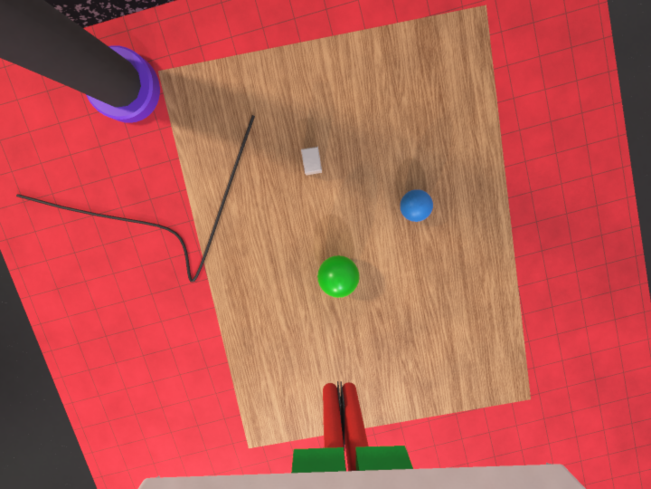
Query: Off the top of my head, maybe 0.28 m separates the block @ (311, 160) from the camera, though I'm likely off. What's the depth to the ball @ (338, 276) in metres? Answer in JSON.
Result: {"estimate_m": 0.402}
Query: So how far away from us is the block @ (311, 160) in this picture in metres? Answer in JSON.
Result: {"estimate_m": 0.407}
